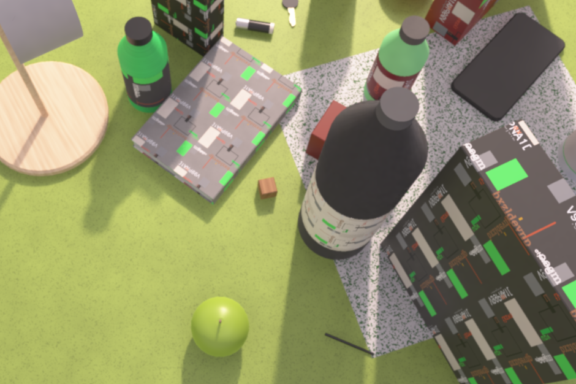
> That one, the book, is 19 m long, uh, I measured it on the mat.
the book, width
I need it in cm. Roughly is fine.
13 cm
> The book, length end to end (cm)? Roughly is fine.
19 m can't be right. It looks like about 19 cm.
